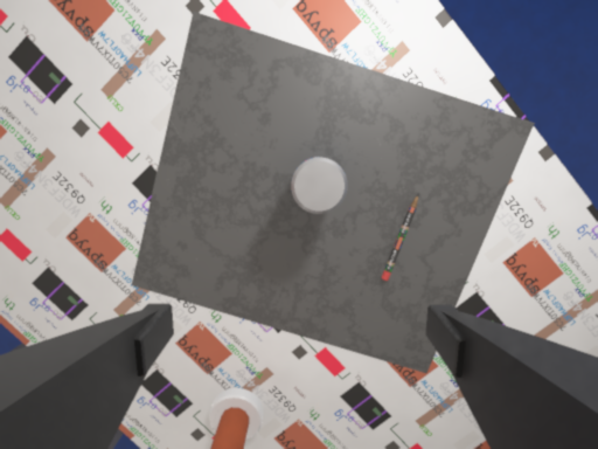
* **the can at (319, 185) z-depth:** 0.405 meters
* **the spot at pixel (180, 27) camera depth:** 0.49 meters
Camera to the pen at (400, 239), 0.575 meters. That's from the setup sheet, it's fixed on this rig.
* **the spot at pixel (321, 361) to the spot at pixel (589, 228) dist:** 0.503 meters
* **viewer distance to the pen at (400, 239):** 0.575 meters
